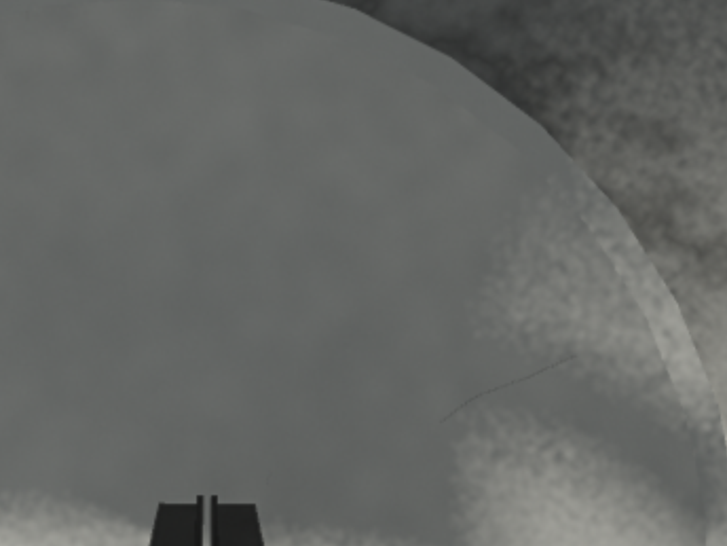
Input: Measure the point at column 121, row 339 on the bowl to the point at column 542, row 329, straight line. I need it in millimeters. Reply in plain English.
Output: They're about 48 mm apart.
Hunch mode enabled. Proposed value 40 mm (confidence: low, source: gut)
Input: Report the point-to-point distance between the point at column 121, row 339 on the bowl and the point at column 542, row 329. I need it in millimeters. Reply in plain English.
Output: It comes to 48 mm.
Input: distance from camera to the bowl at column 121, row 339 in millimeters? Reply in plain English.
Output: Its depth is about 111 mm.
